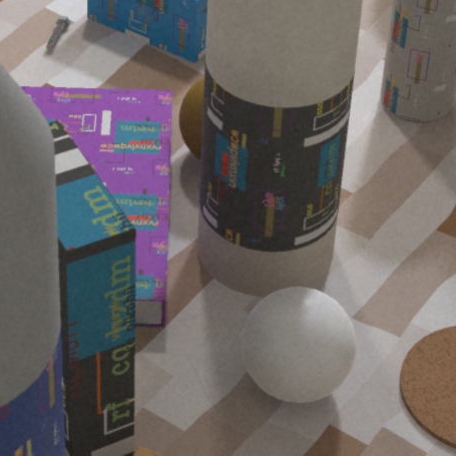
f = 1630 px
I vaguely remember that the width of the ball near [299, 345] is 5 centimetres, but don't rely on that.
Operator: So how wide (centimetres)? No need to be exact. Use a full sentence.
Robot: For the ball near [299, 345], the width is 6 centimetres.
